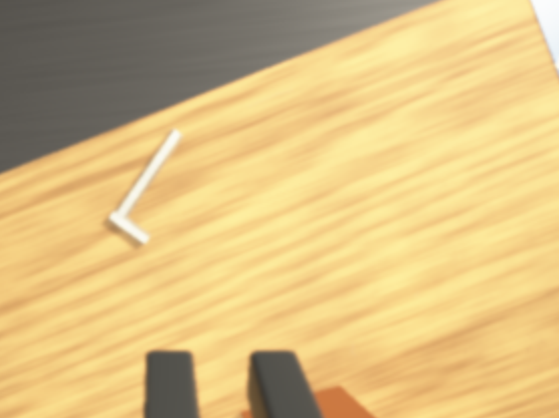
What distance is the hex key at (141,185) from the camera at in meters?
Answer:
0.309 m.
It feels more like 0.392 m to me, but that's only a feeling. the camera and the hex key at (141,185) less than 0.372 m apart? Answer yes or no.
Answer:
Yes.
